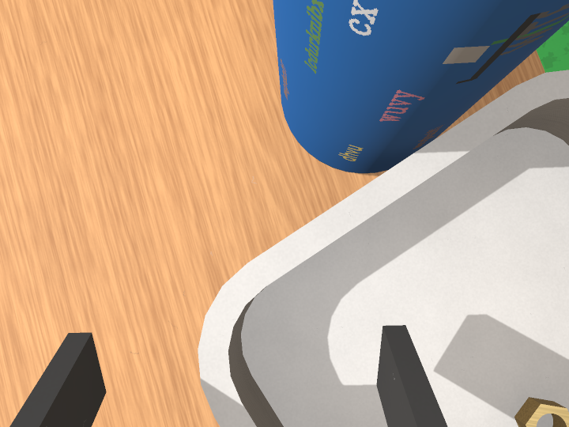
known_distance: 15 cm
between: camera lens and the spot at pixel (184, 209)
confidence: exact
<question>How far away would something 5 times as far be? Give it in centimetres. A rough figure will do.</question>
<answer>75 cm</answer>
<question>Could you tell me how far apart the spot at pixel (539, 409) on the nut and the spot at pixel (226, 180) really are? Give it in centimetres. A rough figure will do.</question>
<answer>12 cm</answer>
